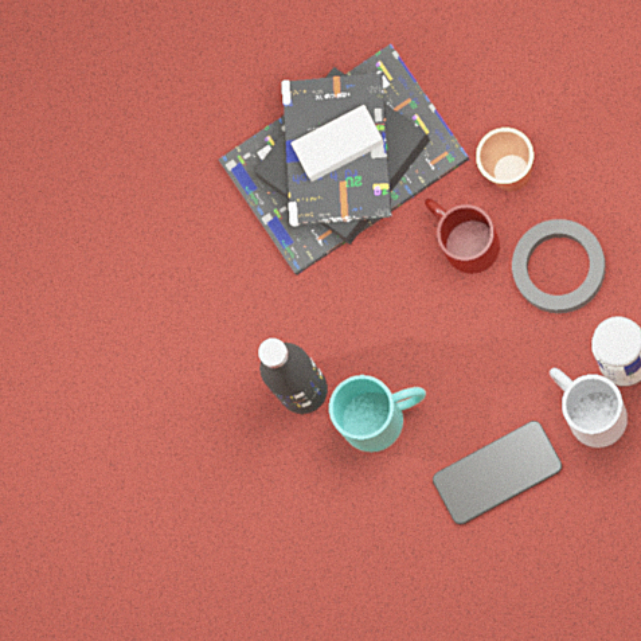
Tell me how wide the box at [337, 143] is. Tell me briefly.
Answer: My estimate is 0.05 meters.
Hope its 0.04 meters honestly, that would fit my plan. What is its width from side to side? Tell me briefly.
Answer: Roughly 0.05 meters.
